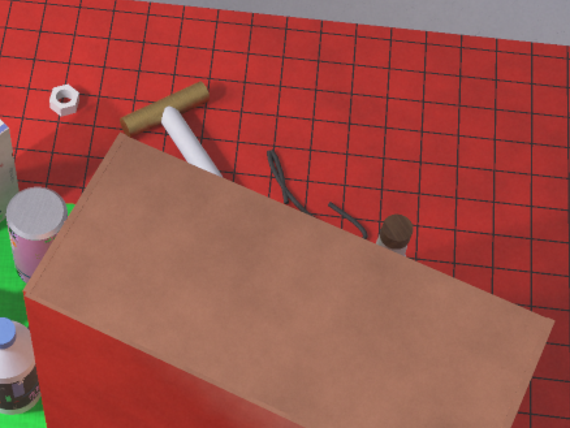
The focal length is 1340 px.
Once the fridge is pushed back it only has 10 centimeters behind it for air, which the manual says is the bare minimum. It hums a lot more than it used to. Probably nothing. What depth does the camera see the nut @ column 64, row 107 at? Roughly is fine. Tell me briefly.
161 centimeters or so.
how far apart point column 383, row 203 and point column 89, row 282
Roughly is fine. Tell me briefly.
About 60 centimeters, straight-line.
